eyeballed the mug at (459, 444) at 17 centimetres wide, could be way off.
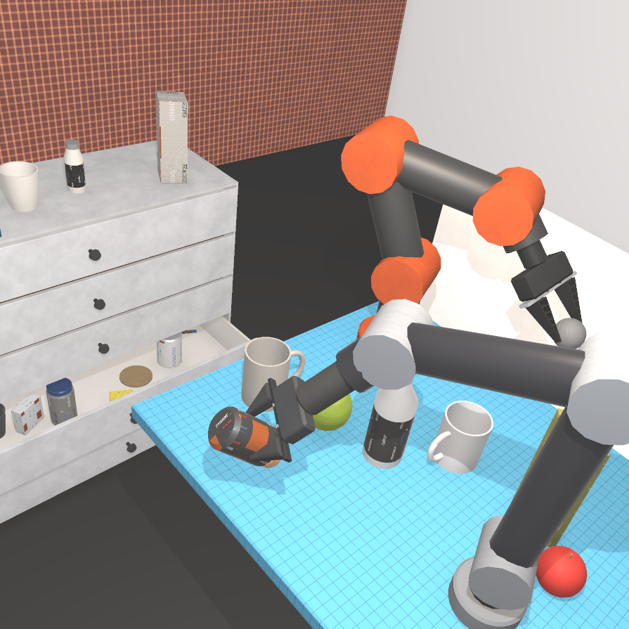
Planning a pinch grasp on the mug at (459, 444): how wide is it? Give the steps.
Depth ≈ 106.7 cm
Edges: (439, 427), (483, 446)
Apparent span = sqrt((483 - 439)^2 + (446 - 427)^2) = 48 px
Focal length ≈ 660 px
Physical span = depth * apparent span / focal length = 106.7 * 48 / 660 = 7.8 cm
